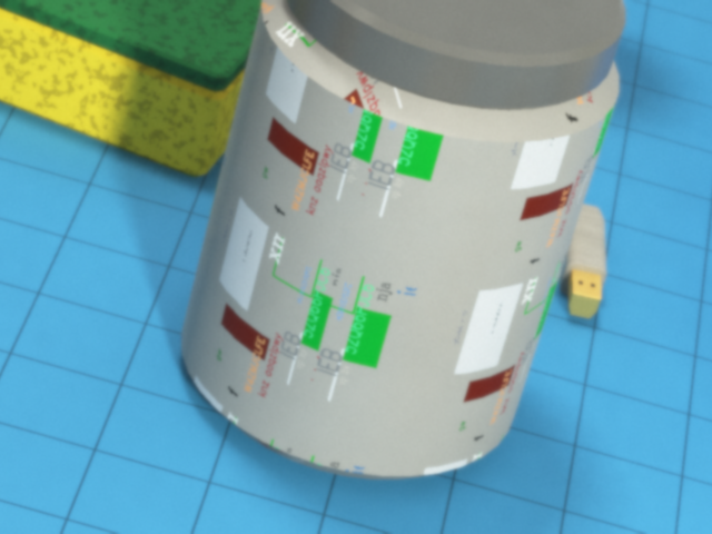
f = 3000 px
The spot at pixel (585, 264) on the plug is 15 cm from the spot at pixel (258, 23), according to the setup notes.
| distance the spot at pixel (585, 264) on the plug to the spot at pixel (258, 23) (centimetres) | 15 |
